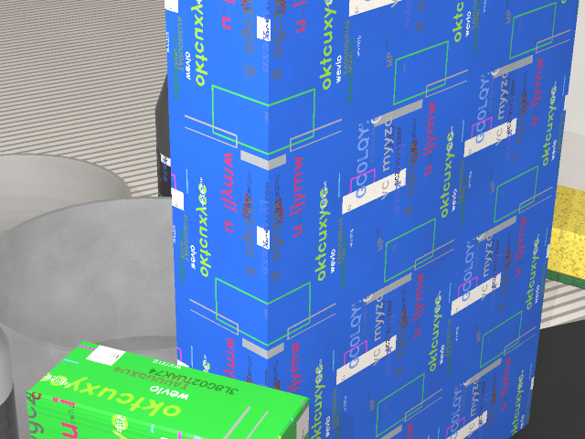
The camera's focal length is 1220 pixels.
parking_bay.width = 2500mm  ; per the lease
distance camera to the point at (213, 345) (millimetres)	498
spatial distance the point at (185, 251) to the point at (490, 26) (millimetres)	161
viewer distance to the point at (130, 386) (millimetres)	426
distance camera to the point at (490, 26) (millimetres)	517
